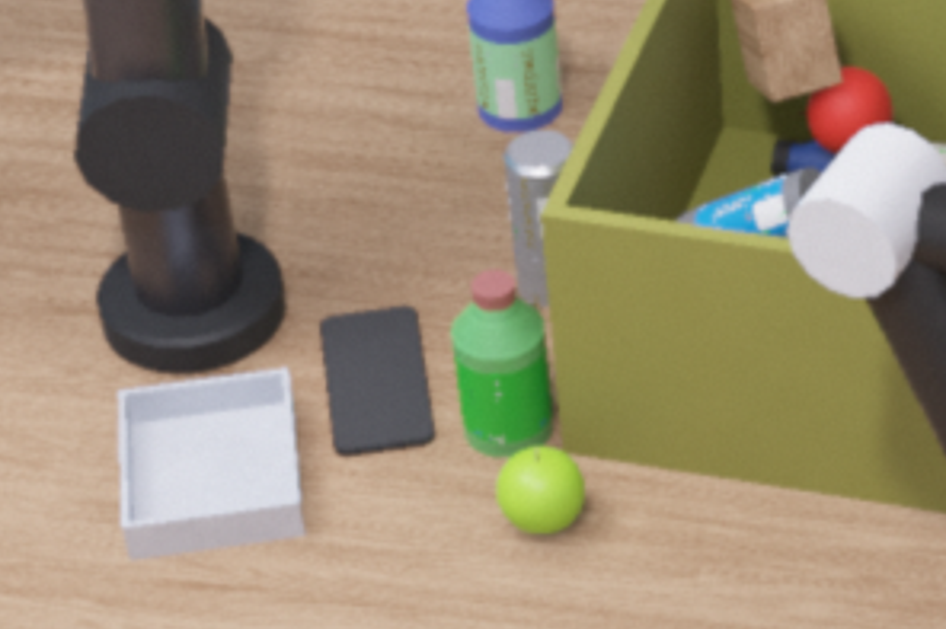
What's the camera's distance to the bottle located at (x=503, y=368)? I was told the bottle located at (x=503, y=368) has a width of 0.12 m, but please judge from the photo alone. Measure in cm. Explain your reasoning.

Physical span ≈ 6.4 cm
Edges: (455, 370), (547, 359)
Apparent span = √((547 − 455)² + (370 − 359)²) = 93 px
Focal length ≈ 3250 px
Distance from the camera = focal length × physical span / apparent span = 3250 × 6.4 / 93 = 223.7 cm
